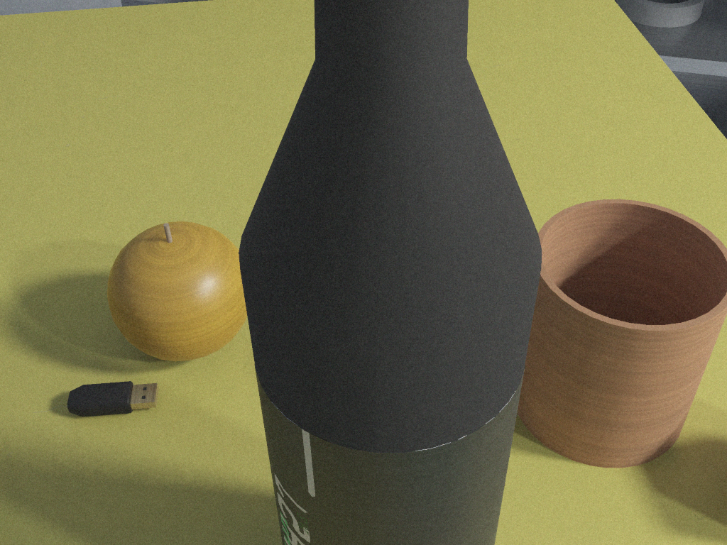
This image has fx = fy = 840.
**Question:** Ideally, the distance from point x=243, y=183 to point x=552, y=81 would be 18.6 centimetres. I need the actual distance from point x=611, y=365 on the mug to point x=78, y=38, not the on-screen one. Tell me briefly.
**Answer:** approx 54.4 centimetres

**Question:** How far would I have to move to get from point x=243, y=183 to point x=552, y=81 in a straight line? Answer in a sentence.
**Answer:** They're about 25.2 centimetres apart.

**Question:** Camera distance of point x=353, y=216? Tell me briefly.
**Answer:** Around 17.6 centimetres.

